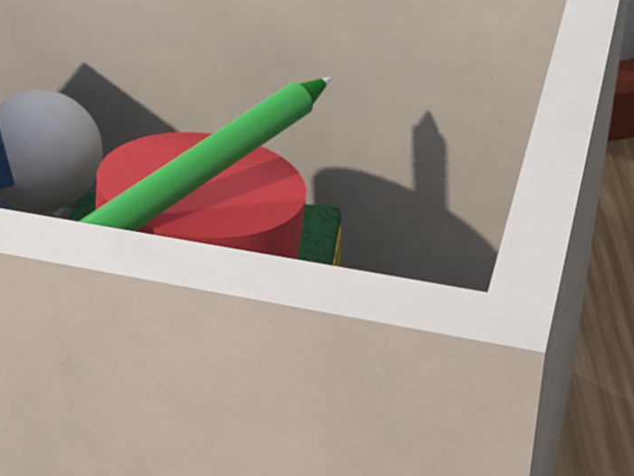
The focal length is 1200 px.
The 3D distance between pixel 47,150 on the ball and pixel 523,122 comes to 15.8 cm.
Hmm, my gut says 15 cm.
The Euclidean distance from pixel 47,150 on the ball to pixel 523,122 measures 15.8 cm.
